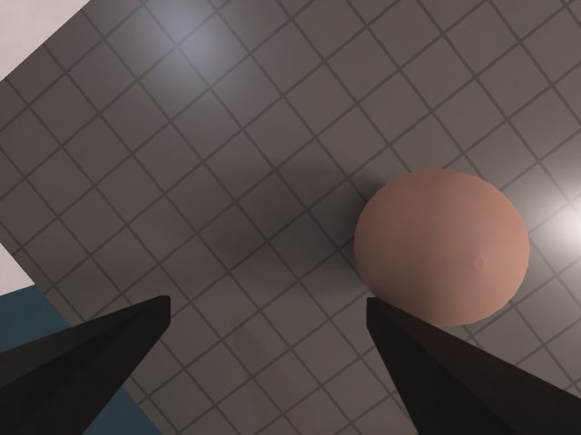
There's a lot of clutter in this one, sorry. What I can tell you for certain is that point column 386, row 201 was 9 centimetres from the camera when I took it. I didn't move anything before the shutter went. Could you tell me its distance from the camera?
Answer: 9 centimetres
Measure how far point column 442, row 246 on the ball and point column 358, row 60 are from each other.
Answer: 9 centimetres
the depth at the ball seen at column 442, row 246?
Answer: 8 centimetres
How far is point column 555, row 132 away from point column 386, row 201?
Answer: 9 centimetres
